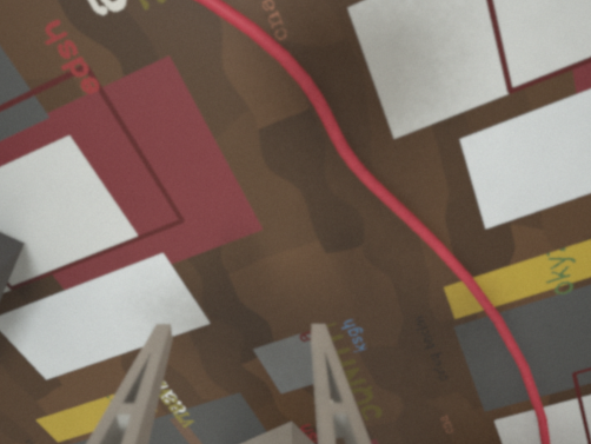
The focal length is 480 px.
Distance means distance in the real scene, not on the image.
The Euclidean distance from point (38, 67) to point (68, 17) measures 2.2 cm.
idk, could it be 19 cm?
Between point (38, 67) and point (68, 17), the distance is 2.2 cm.
